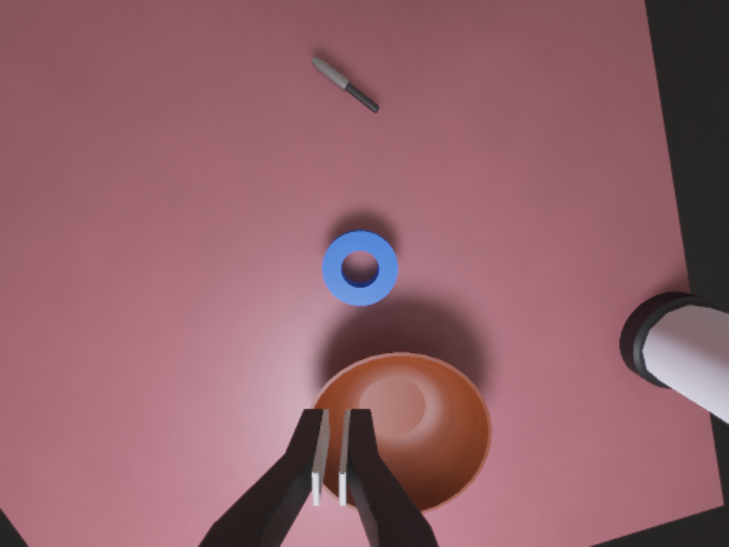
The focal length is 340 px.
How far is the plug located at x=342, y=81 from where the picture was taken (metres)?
0.265 meters
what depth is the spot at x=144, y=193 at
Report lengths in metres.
0.289 meters
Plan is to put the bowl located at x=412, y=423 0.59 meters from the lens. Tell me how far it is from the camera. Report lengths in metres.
0.339 meters
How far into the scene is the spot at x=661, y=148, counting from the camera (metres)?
0.291 meters
